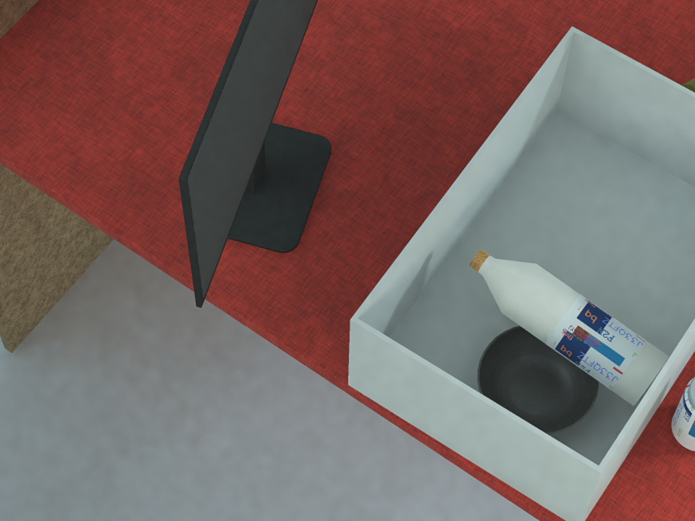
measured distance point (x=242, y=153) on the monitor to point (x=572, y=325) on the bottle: 1.7 feet
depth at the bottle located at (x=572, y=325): 8.3 feet
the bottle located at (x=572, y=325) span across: 0.3 feet
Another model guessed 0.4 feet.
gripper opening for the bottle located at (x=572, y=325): 0.3 feet
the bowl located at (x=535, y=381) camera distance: 8.7 feet
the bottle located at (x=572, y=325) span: 1 foot
